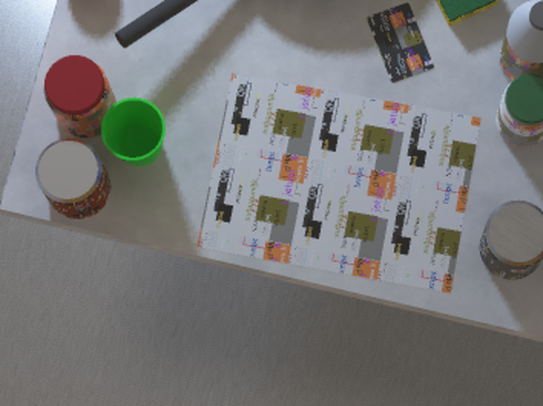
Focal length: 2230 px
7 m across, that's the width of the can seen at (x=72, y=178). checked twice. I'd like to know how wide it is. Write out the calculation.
7 m can't be right, so I'll go by the picture.
Depth ≈ 247.5 cm
Edges: (47, 196), (100, 160)
Apparent size = sqrt((100 - 47)^2 + (196 - 160)^2) = 64 px
Actual size = depth * apparent size / focal length = 247.5 * 64 / 2230 = 7.1 cm
